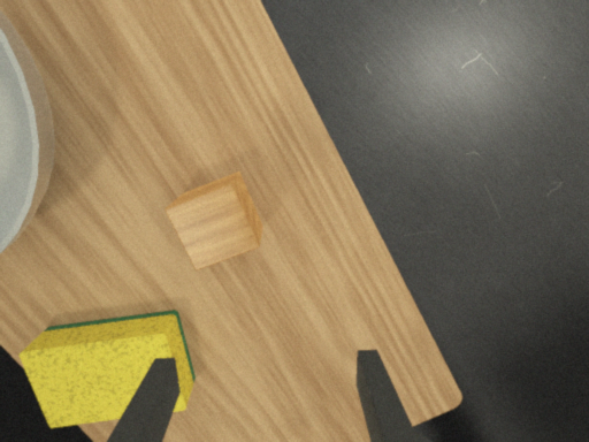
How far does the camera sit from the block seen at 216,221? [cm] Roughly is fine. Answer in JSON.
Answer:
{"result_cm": 22}
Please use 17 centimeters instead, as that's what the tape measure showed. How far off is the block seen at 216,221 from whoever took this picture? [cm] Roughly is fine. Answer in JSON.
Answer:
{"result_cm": 17}
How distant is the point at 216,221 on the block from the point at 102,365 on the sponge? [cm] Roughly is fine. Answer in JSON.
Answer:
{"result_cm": 11}
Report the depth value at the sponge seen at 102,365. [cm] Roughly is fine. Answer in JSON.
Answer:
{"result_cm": 20}
